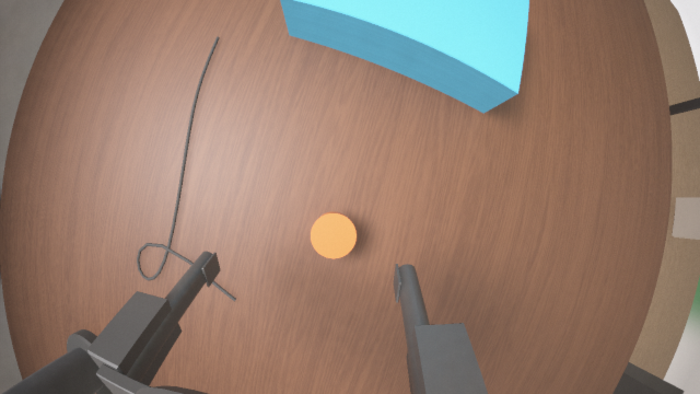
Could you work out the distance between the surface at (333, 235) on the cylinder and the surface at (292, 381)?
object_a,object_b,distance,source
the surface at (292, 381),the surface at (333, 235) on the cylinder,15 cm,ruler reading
15 cm

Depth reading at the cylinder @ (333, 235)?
19.3 cm

